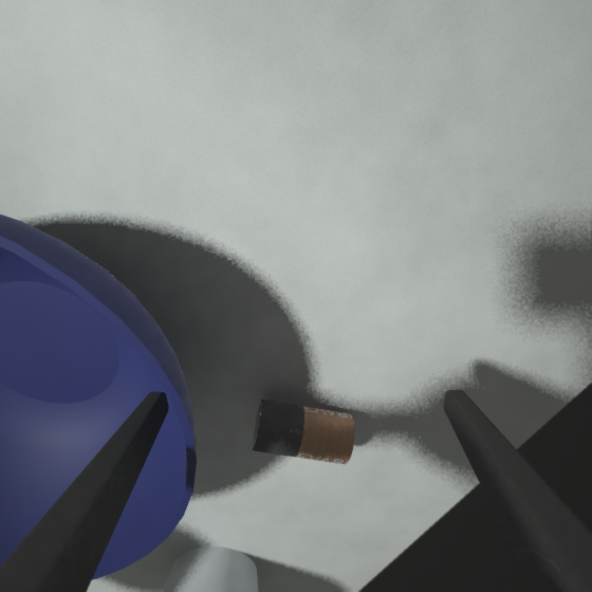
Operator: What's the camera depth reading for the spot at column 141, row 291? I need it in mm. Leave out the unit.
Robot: 168
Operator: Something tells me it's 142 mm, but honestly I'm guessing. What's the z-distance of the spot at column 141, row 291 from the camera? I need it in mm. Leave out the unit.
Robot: 168
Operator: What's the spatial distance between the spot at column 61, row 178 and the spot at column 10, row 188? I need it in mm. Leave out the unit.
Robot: 23
